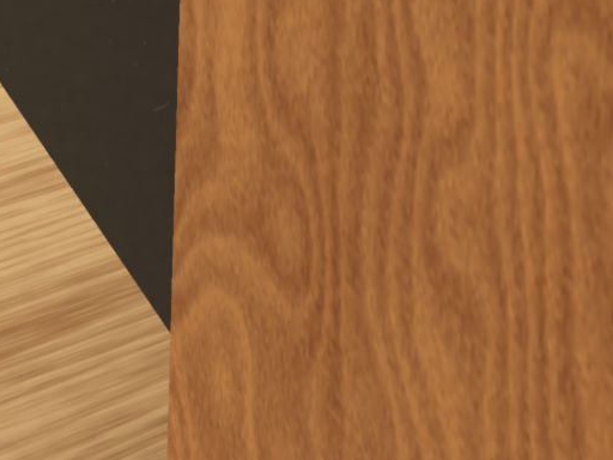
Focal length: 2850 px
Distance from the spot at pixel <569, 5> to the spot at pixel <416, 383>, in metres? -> ~0.064 metres
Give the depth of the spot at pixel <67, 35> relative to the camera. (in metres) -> ~0.493 metres
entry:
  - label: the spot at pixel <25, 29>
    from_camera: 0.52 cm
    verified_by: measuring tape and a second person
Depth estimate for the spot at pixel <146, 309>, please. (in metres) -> ~0.702 metres
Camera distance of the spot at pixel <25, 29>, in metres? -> It looks closer to 0.521 metres, so I'd double-check that 0.52 cm.
